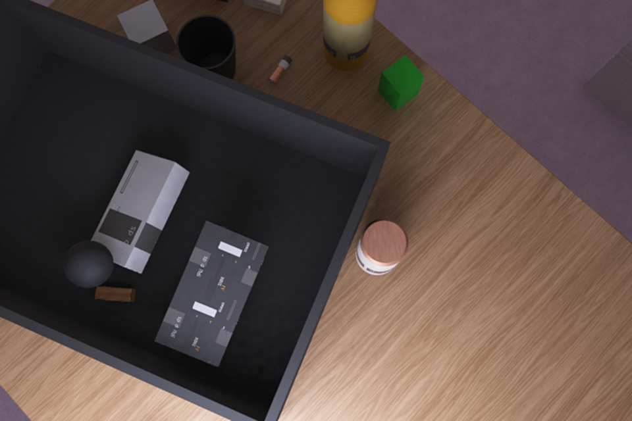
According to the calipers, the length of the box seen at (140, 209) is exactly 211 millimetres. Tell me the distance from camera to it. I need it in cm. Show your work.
Physical span ≈ 21.1 cm, as given
Endpoints: (114, 261), (163, 158)
Apparent span = √((163 - 114)² + (261 - 158)²) = 114 px
Focal length ≈ 610 px
Depth = focal length × physical span / apparent span = 610 × 21.1 / 114 = 112.9 cm
